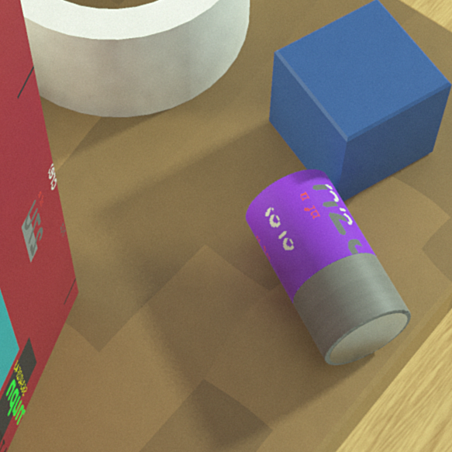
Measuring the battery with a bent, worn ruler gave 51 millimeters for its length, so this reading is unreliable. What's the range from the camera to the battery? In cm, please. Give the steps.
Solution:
True size: about 6.7 cm
Endpoints: (279, 179), (375, 350)
Apparent size = sqrt((375 - 279)^2 + (350 - 179)^2) = 196 px
Focal length: about 1280 px
Distance from the camera = focal length * true size / apparent size = 1280 * 6.7 / 196 = 43.8 cm
